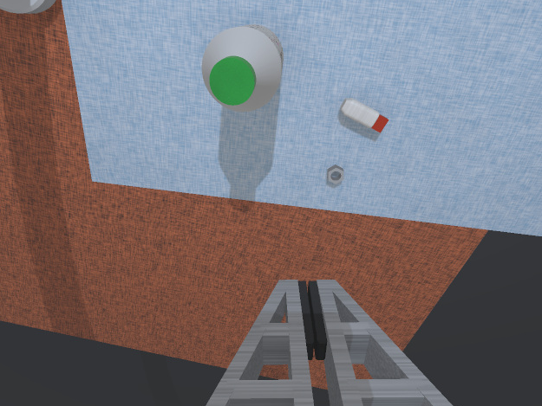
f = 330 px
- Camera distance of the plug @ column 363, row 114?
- The plug @ column 363, row 114 sits about 14.4 inches away.
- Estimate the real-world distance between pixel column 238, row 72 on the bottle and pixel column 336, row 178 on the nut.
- I get 9.1 inches.
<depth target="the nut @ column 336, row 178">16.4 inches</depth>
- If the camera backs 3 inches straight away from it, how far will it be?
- That comes to 19.4 inches.
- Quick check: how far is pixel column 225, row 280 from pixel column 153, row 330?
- Straight line: 7.1 inches.
